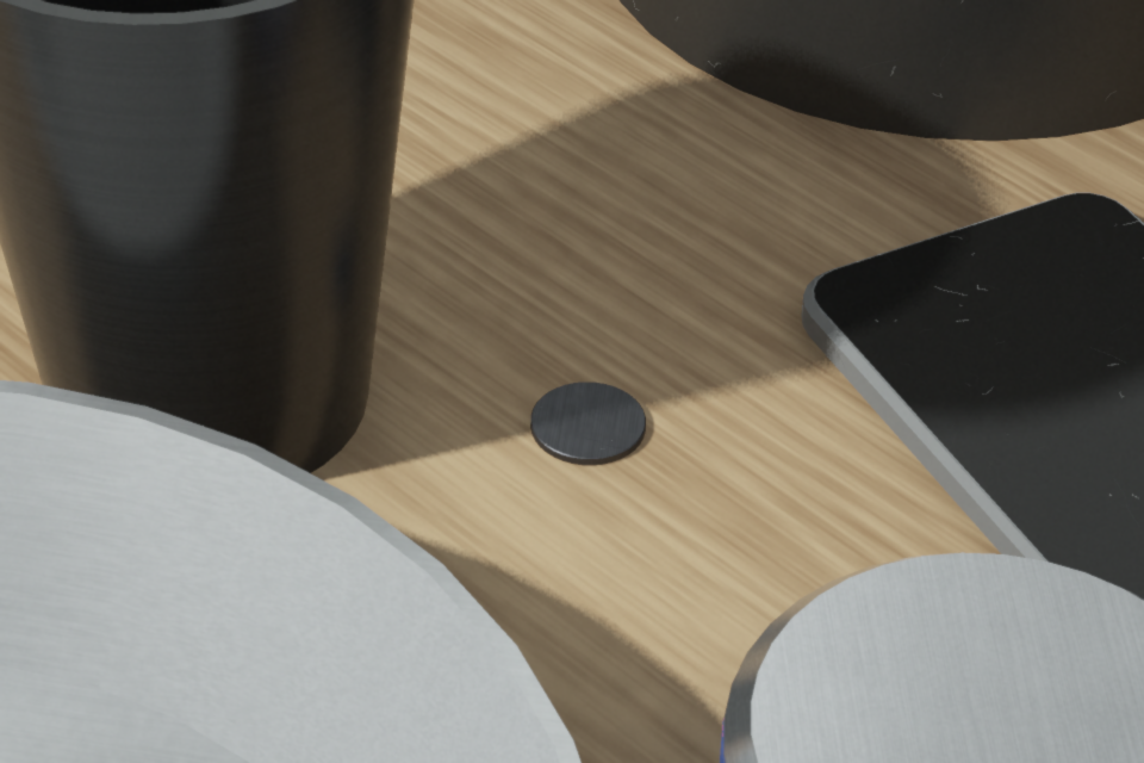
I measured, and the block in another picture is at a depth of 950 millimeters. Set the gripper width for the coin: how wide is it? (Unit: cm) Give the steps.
Depth ≈ 53.6 cm
Endpoints: (530, 423), (645, 423)
Apparent size = 645 − 530 = 115 px
Focal length ≈ 2840 px
Real size = depth × apparent size ÷ focal length = 53.6 × 115 ÷ 2840 = 2.2 cm
